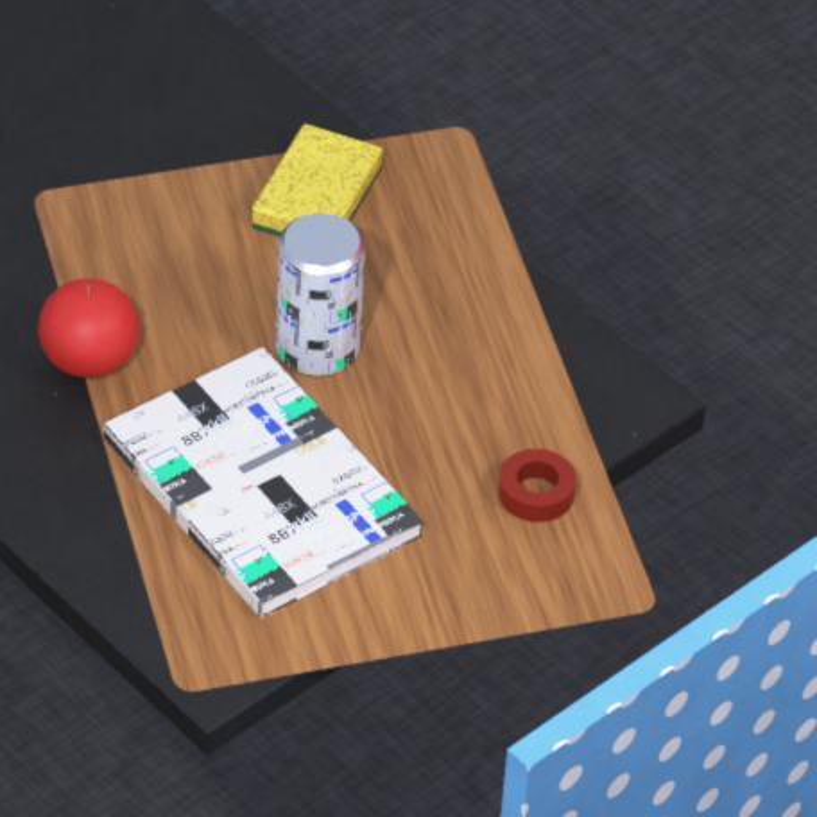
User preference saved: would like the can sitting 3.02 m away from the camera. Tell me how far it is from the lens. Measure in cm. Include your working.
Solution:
Real size ≈ 13.2 cm
Edge pixels: (317, 375), (322, 214)
Size in pixels = √((322 - 317)² + (375 - 214)²) = 161 px
Focal length ≈ 4360 px
Depth = focal length · real size / size in pixels = 4360 · 13.2 / 161 = 357.5 cm
